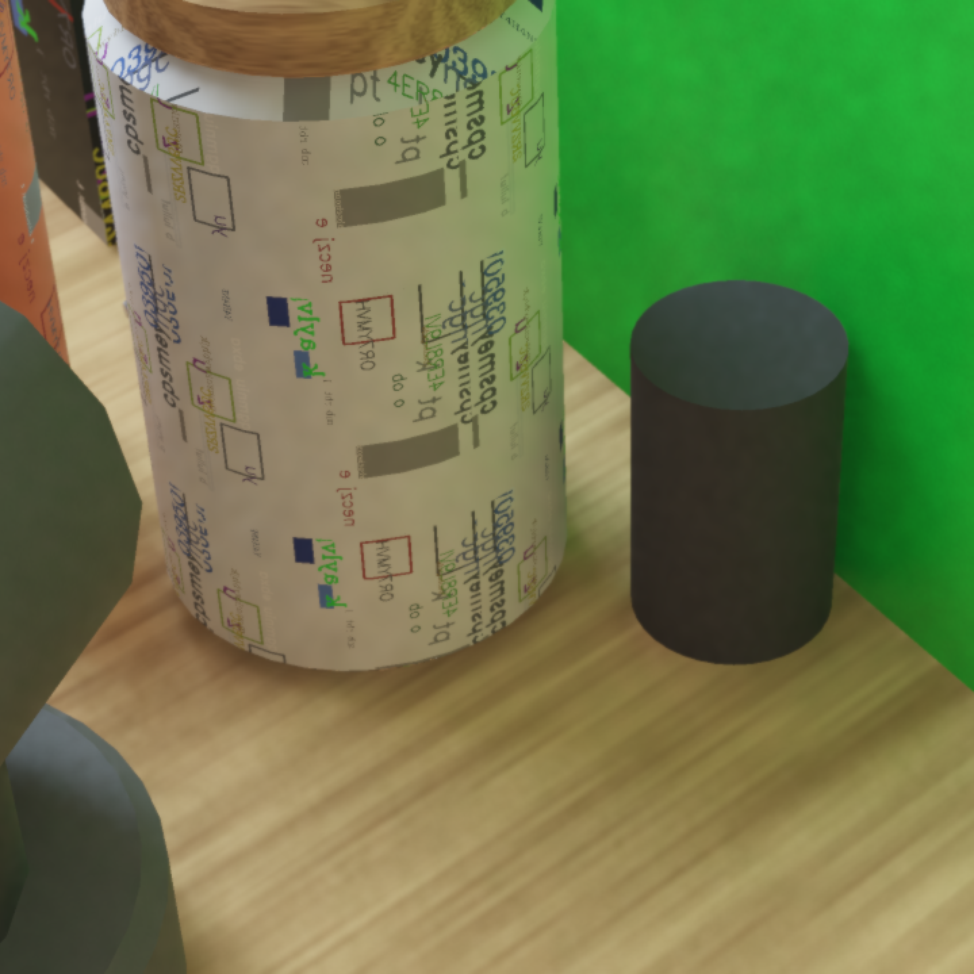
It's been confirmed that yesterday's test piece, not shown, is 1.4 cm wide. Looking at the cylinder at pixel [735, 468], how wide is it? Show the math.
Depth ≈ 49.8 cm
Opposite edges: (631, 472), (839, 472)
Span in pixels = 839 - 631 = 208 px
Focal length ≈ 2630 px
True span = depth · span in pixels / focal length = 49.8 · 208 / 2630 = 3.9 cm
